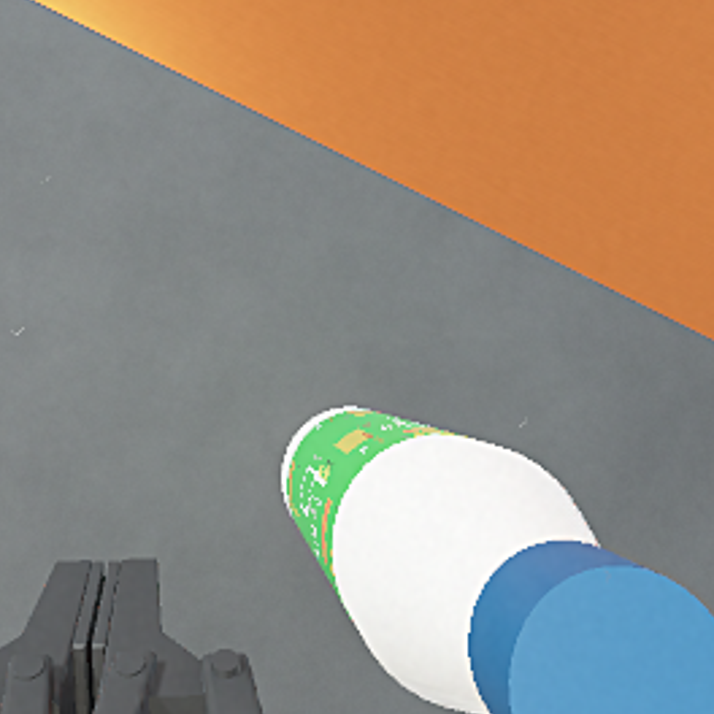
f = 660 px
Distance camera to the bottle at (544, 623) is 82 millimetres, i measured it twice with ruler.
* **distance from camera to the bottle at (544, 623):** 82 millimetres
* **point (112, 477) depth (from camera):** 196 millimetres
